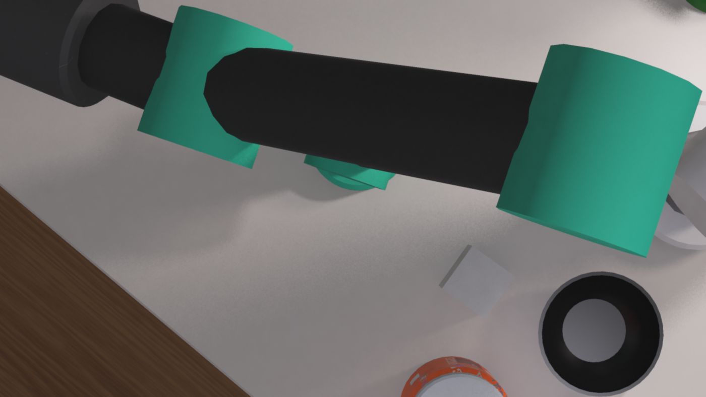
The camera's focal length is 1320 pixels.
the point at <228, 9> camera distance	1087 mm
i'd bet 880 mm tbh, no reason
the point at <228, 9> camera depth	1087 mm
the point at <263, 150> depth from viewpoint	1086 mm
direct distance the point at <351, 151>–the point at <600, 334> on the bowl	543 mm
